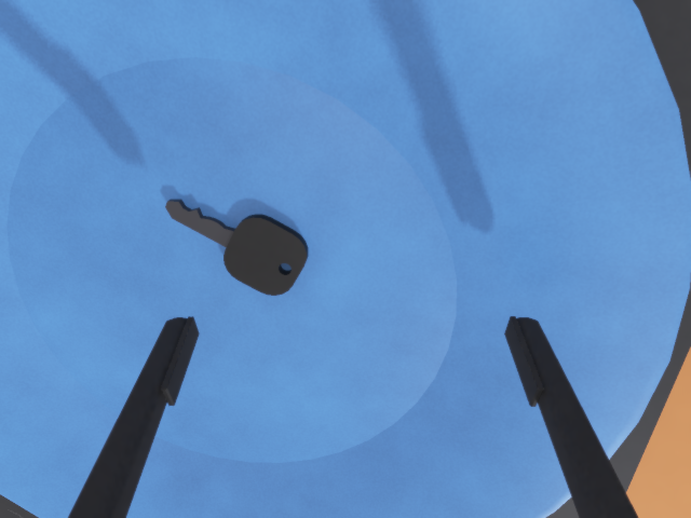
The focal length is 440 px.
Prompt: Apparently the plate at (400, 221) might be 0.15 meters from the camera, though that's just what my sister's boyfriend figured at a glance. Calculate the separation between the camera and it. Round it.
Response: 0.13 meters

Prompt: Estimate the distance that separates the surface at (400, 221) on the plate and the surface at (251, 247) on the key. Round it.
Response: 0.04 meters

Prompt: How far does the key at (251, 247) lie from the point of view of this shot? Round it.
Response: 0.13 meters

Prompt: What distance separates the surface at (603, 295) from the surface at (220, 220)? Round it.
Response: 0.11 meters

